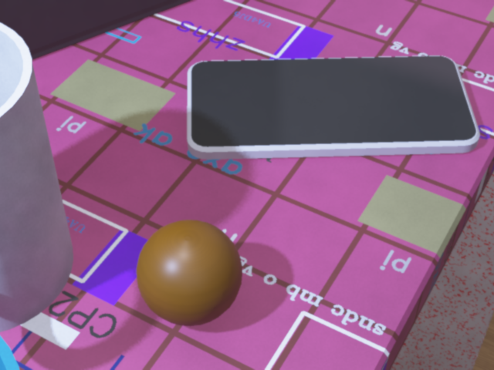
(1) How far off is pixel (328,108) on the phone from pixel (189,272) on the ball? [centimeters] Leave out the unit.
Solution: 14.6
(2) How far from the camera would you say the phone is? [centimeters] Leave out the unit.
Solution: 43.9
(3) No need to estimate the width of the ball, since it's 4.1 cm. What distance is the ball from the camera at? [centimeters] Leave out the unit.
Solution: 32.9
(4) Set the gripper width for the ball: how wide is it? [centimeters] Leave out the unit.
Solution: 4.1
